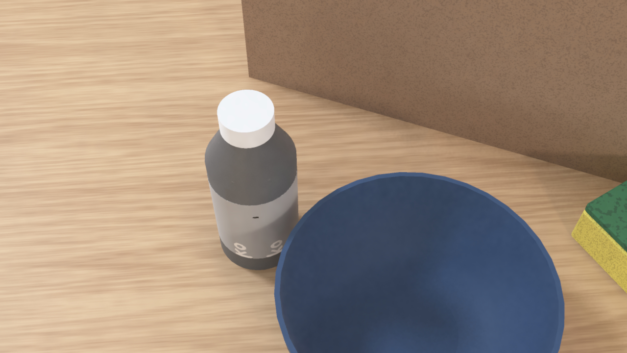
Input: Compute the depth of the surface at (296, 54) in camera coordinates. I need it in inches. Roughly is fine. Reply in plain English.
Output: About 21 inches.
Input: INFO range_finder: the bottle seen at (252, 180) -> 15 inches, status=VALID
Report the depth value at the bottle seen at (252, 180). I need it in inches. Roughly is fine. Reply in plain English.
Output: The stated value is 15 inches.
